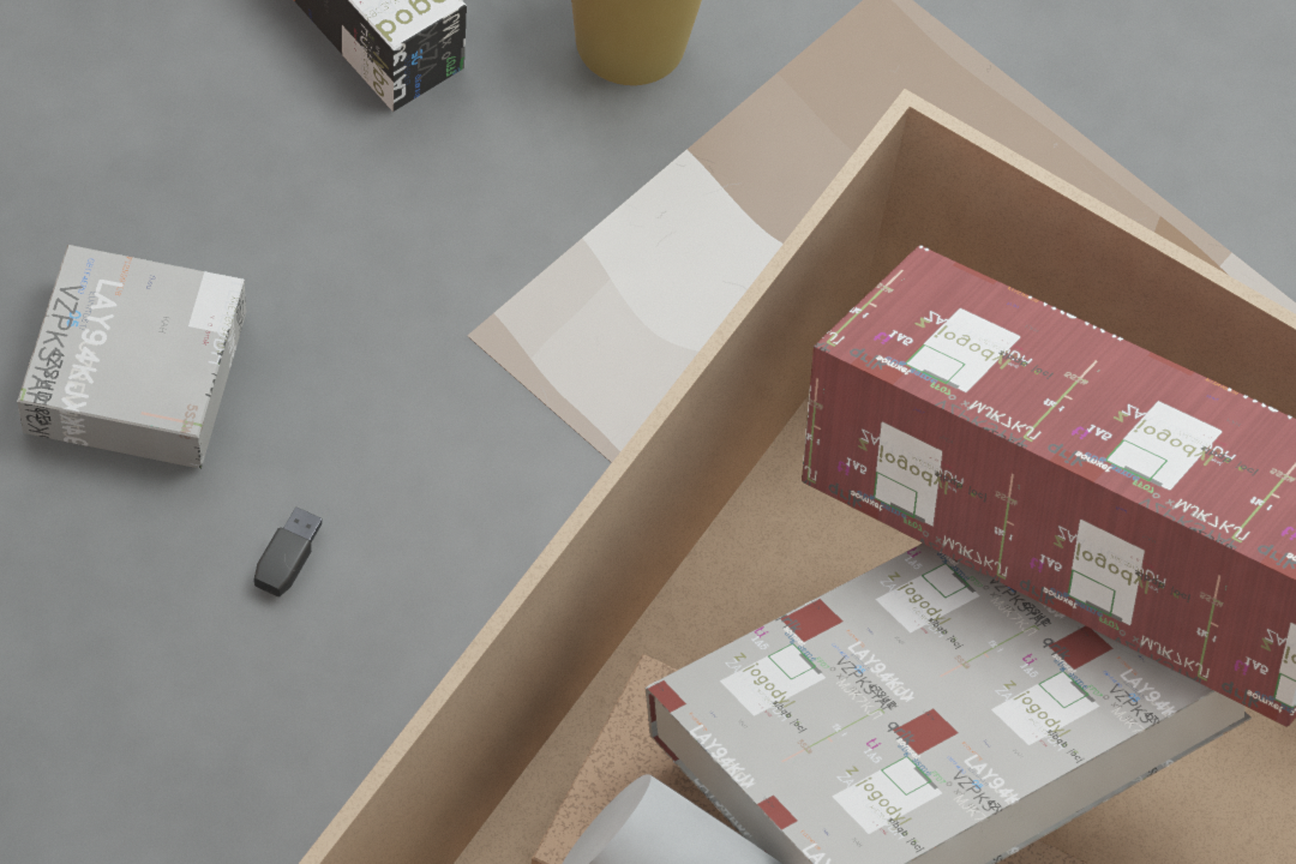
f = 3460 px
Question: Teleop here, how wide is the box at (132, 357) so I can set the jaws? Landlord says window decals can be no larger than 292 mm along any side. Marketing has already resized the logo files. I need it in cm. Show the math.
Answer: Depth ~ 138.5 cm
Edges: (38, 337), (227, 375)
Size in the image = sqrt((227 - 38)**2 + (375 - 337)**2) = 193 px
True size = depth * size in the image / focal length = 138.5 * 193 / 3460 = 7.7 cm
